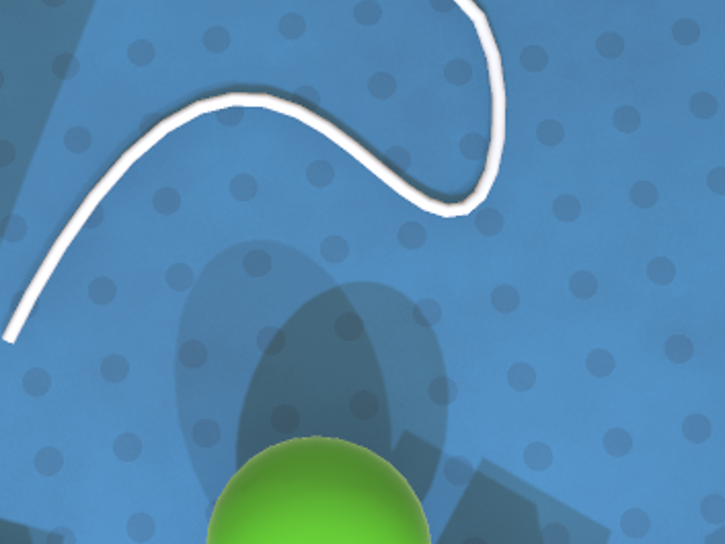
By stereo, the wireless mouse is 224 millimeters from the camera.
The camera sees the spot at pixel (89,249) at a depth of 287 millimeters.
